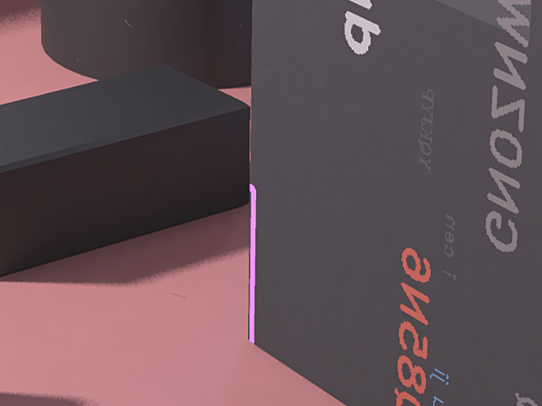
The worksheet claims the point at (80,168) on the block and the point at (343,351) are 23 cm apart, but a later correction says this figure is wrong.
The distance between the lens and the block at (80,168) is 55 cm.
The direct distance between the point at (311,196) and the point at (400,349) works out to 3.5 cm.
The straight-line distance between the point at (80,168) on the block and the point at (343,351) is 8.7 cm.
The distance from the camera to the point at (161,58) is 64.8 cm.
